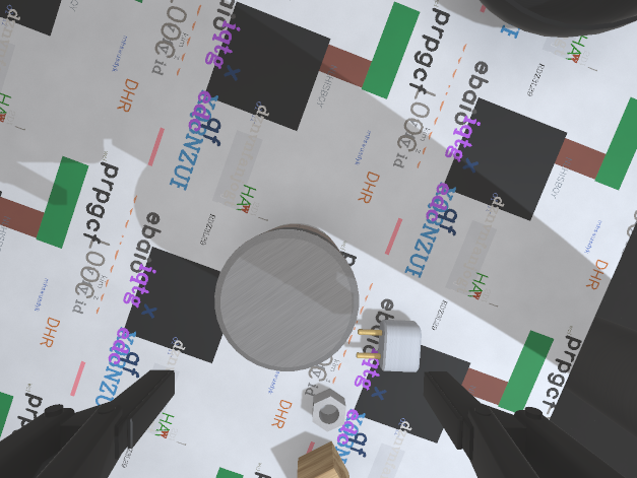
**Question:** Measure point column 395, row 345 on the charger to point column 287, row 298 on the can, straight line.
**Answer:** roughly 0.128 m

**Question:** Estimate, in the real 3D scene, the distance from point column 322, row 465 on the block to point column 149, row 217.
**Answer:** roughly 0.236 m

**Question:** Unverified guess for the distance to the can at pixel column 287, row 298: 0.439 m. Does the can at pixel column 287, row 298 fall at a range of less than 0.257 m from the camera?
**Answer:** yes

